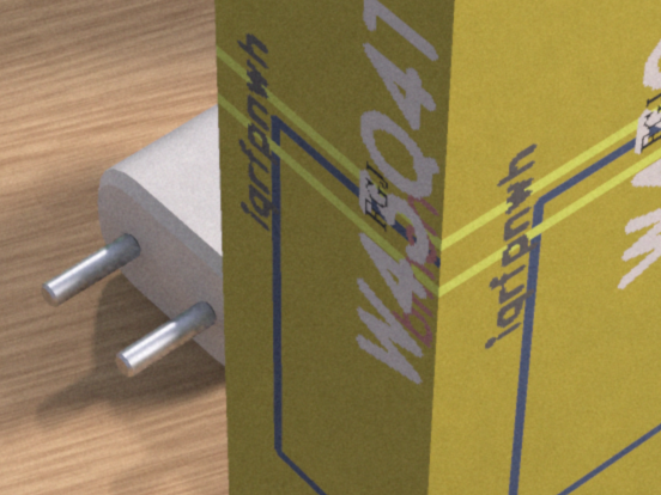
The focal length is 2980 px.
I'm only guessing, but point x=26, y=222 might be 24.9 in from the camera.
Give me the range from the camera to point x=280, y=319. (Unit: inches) Around 14.4 in.
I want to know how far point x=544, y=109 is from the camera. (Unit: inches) Around 12.6 in.
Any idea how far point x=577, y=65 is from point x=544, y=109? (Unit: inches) Around 0.2 in.
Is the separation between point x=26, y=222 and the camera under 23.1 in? Yes.
